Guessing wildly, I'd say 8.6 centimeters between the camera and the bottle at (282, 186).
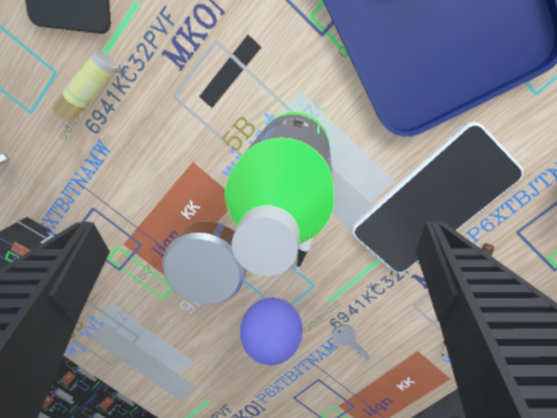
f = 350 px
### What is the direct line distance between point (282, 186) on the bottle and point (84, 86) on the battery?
That's roughly 24 centimeters.

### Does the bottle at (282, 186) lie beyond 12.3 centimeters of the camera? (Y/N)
Y

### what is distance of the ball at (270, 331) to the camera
Depth: 35.3 centimeters.

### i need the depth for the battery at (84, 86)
About 31.4 centimeters.

